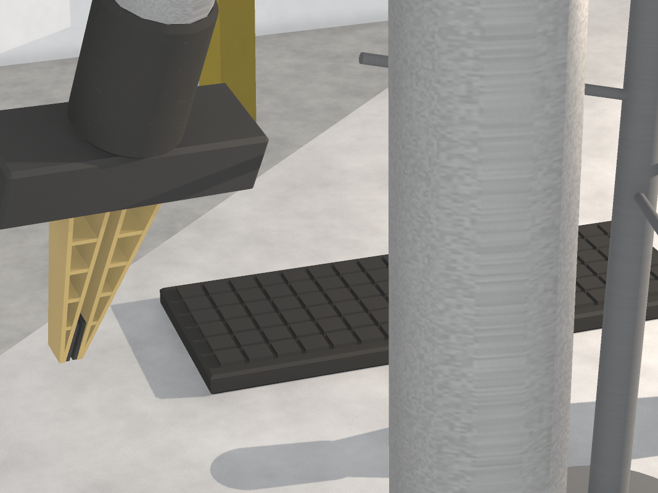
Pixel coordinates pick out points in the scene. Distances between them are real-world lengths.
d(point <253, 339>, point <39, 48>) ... 248.2 cm
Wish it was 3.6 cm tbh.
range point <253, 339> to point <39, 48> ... 248.2 cm
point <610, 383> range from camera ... 89.5 cm
